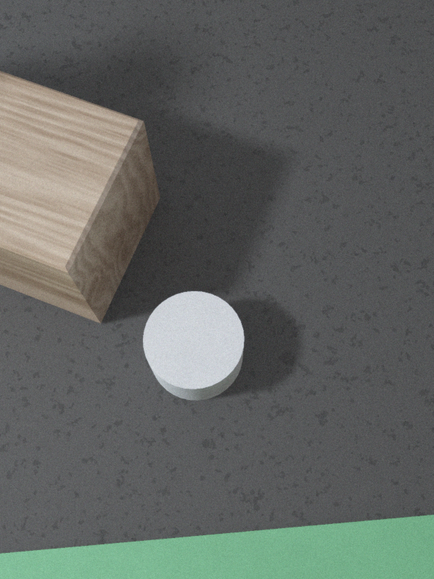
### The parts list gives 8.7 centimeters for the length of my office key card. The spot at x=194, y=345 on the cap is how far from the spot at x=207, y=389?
About 1.7 centimeters apart.

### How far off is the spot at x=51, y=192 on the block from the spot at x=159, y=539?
It's about 12.9 centimeters.

